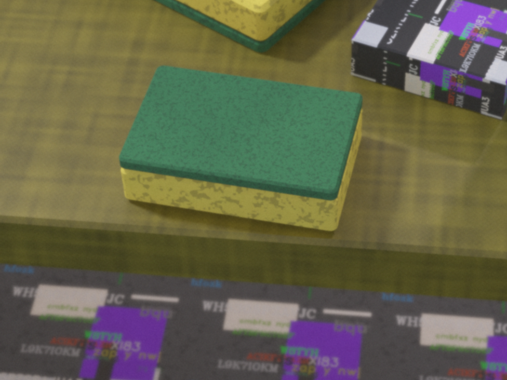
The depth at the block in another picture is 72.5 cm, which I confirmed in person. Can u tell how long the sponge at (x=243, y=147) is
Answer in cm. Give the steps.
Distance ≈ 53.5 cm
Edges: (130, 128), (354, 163)
Size in the image = √((354 − 130)² + (163 − 128)²) = 227 px
Focal length ≈ 1370 px
Physical size = distance × size in the image ÷ focal length = 53.5 × 227 ÷ 1370 = 8.9 cm
